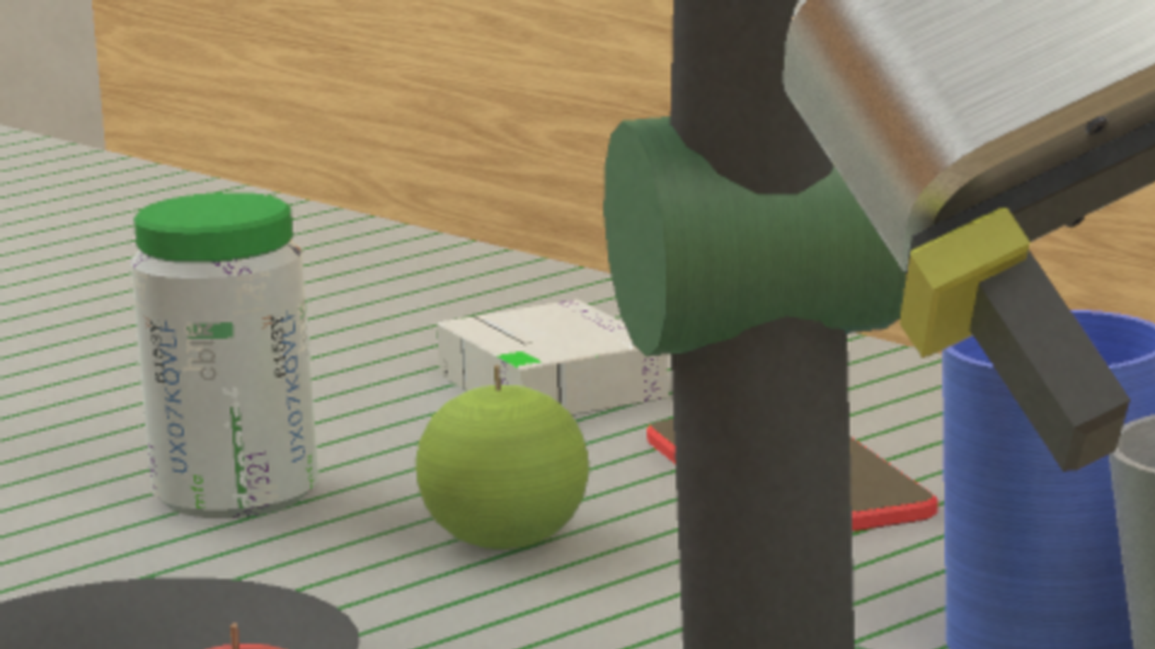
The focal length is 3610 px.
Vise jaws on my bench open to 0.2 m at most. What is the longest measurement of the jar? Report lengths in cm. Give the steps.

Distance from the camera ≈ 149.4 cm
Edge pixels: (211, 195), (237, 516)
Span in the image = √((237 − 211)² + (516 − 195)²) = 322 px
Physical span = distance from the camera × span in the image ÷ focal length = 149.4 × 322 ÷ 3610 = 13.3 cm
